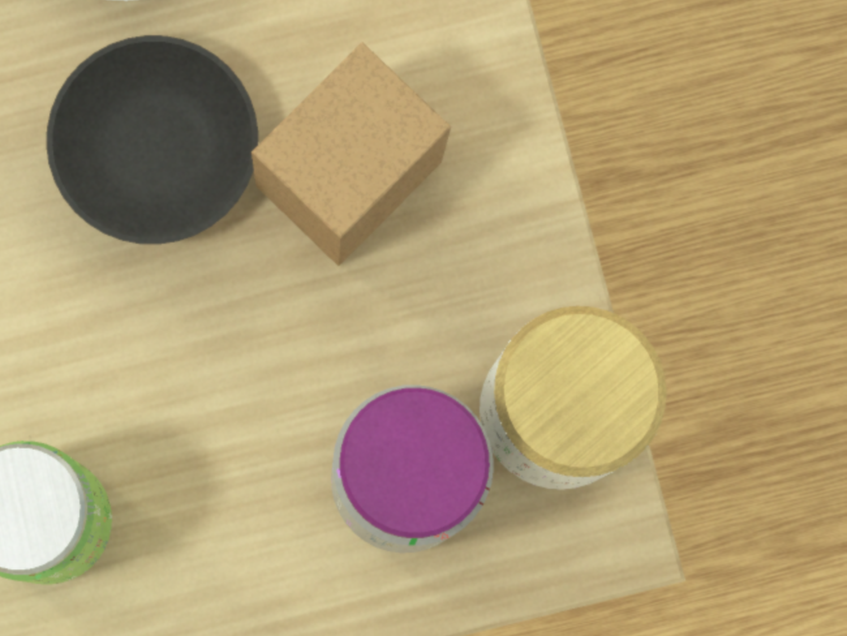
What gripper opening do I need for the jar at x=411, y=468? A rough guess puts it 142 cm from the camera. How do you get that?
Distance ≈ 110.3 cm
Edges: (332, 468), (493, 468)
Size in the image = 493 − 332 = 161 px
Focal length ≈ 2650 px
Actual size = distance × size in the image / focal length = 110.3 × 161 / 2650 = 6.7 cm
